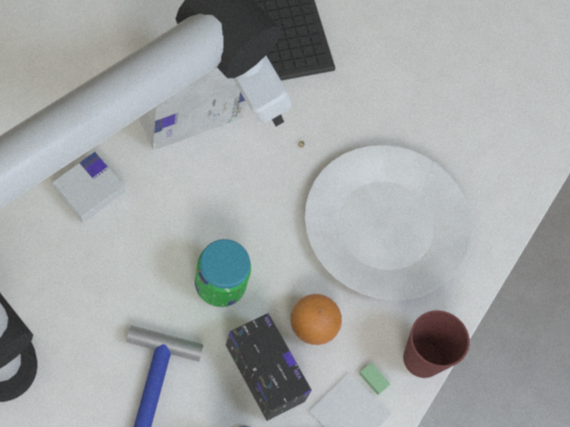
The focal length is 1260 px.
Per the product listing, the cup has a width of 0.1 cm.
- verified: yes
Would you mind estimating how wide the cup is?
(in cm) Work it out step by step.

0.1 cm can't be right, so I'll go by the picture.
Distance from the camera ≈ 178.4 cm
Opposite edges: (403, 357), (464, 326)
Span in the image = sqrt((464 - 403)^2 + (357 - 326)^2) = 68 px
Physical span = distance from the camera * span in the image / focal length = 178.4 * 68 / 1260 = 9.6 cm
